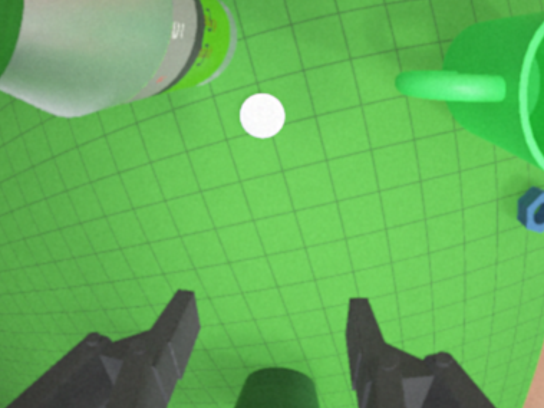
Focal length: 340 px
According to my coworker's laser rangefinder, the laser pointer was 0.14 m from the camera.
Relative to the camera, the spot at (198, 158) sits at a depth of 0.193 m.
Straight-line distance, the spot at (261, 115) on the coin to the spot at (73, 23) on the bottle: 0.128 m.
